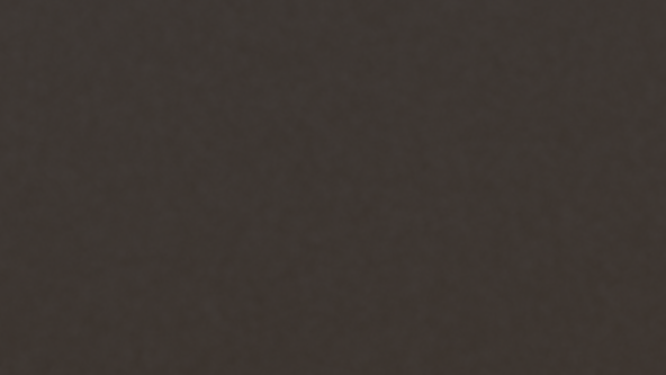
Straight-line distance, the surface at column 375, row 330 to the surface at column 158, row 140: 0.1 m.
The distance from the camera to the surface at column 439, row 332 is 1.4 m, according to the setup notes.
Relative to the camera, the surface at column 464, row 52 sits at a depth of 1.35 m.
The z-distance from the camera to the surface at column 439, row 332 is 1.4 m.
